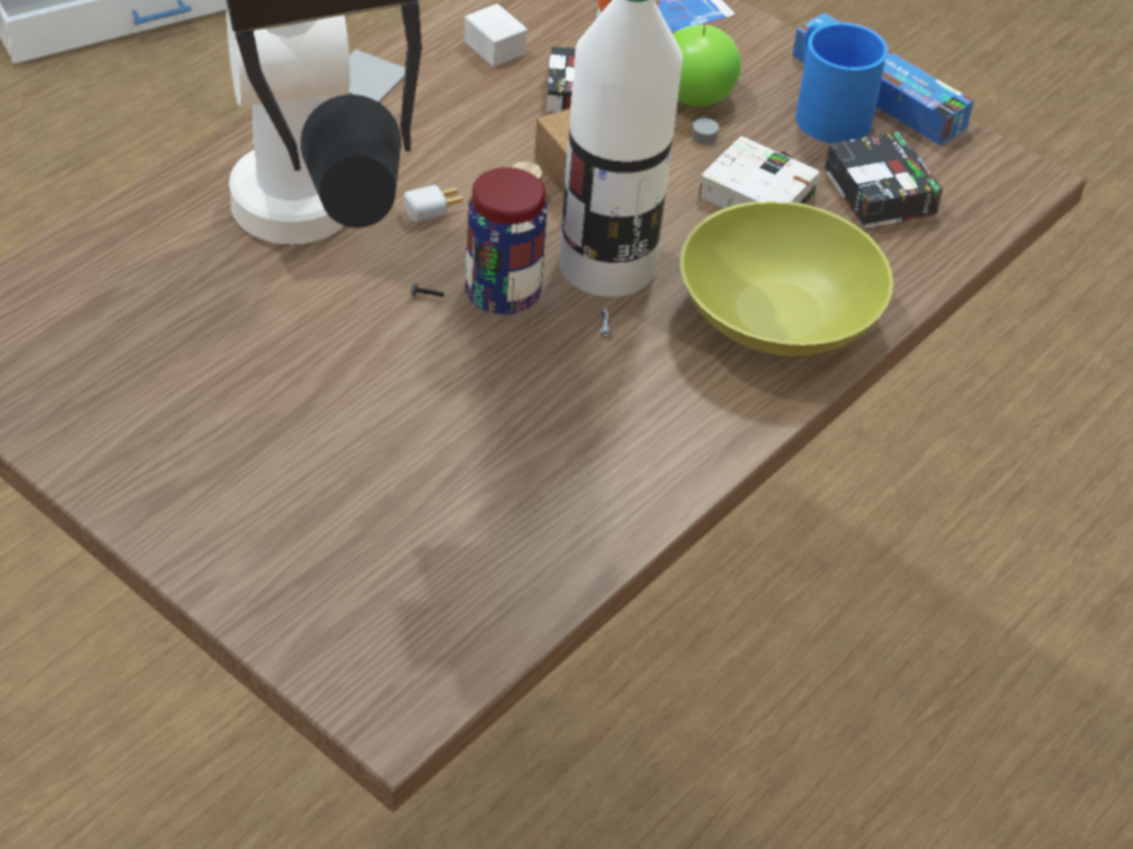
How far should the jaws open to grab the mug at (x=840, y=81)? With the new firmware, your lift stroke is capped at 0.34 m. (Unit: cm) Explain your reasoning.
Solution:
Distance from the camera: about 193.3 cm
Edges: (802, 75), (877, 90)
Size in the image = sqrt((877 - 802)^2 + (90 - 75)^2) = 76 px
Focal length: about 2030 px
Physical size = distance from the camera * size in the image / focal length = 193.3 * 76 / 2030 = 7.2 cm
